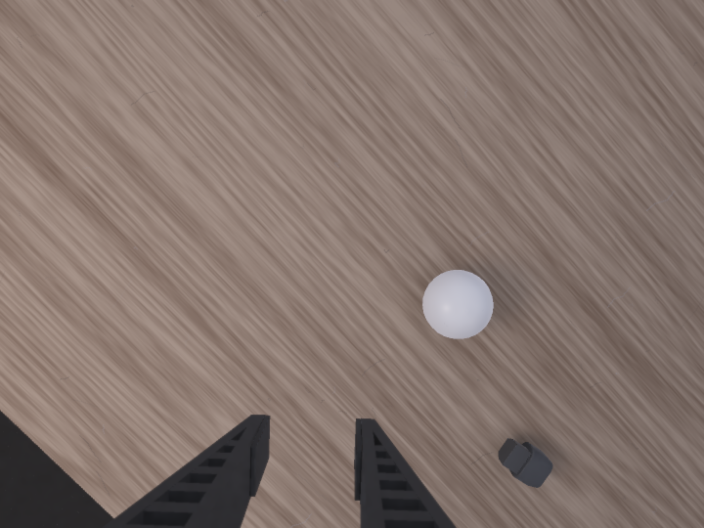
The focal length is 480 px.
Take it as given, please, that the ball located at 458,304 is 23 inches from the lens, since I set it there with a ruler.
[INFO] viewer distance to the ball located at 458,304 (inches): 23
